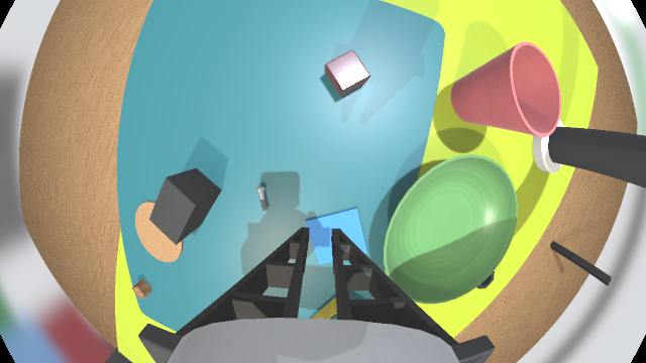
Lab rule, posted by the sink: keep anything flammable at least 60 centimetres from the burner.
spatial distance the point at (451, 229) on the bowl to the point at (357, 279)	22 centimetres
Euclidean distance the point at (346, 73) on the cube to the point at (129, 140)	30 centimetres
